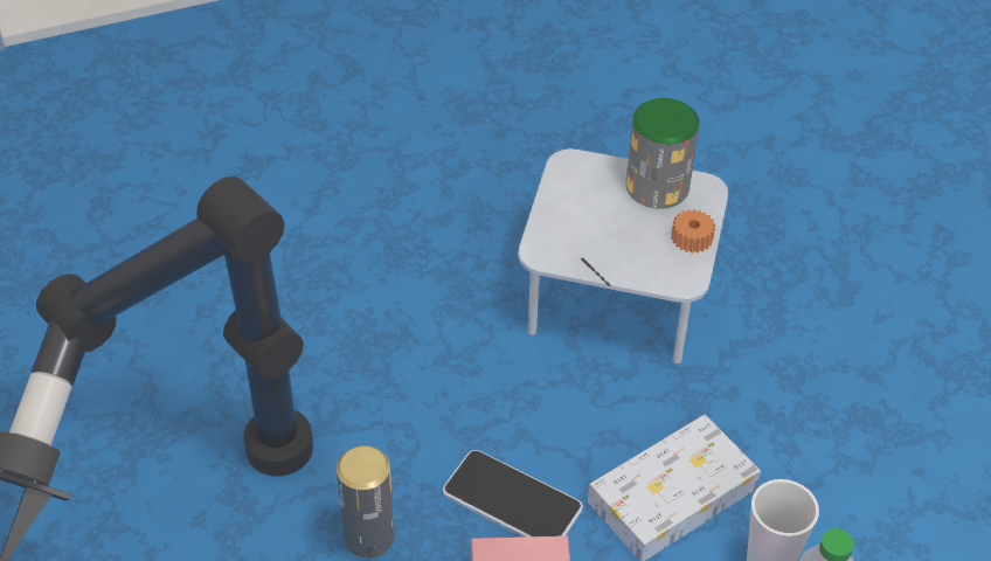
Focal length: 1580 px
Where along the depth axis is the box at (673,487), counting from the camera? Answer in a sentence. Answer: Measured from the camera, the box at (673,487) is 1.66 metres away.
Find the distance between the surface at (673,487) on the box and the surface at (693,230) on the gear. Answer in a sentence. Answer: Measured point to point, the surface at (673,487) on the box and the surface at (693,230) on the gear are 0.29 metres apart.
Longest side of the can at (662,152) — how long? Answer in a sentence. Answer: The span of the can at (662,152) along its longest direction is 0.12 metres.
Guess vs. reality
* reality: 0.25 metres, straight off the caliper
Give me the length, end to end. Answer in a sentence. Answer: The overall length of the can at (662,152) works out to 0.25 metres.
